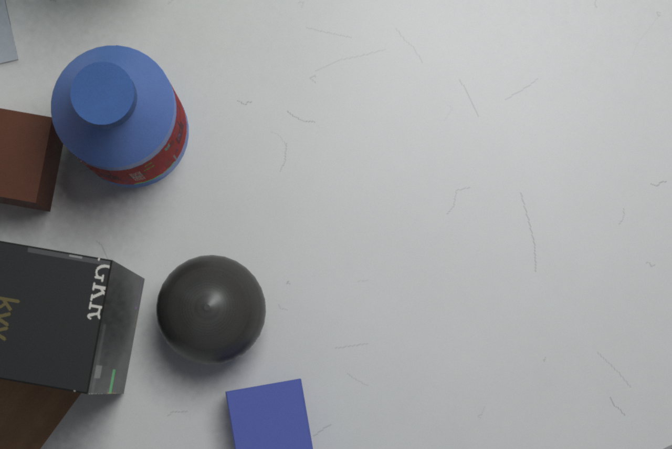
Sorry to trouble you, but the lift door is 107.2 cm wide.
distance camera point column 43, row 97 93.6 cm.
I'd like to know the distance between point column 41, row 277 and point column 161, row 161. 11.8 cm.
